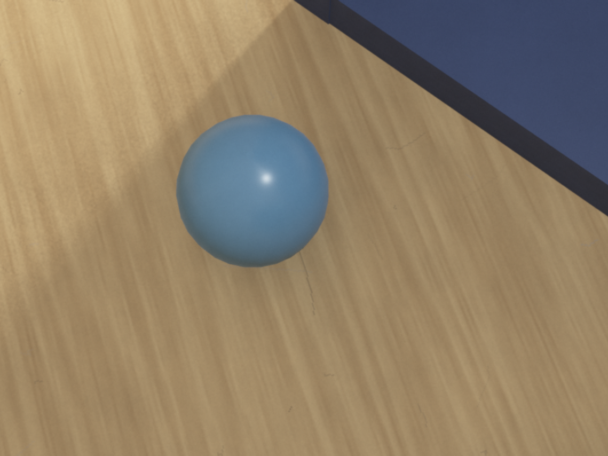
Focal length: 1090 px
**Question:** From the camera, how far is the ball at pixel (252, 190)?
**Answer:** Looks like 0.285 m.

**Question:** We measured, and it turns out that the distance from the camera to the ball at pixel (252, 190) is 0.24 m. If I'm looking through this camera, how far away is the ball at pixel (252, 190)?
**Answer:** From what you told me, 0.24 m.

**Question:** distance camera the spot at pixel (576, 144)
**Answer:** Depth: 0.27 m.

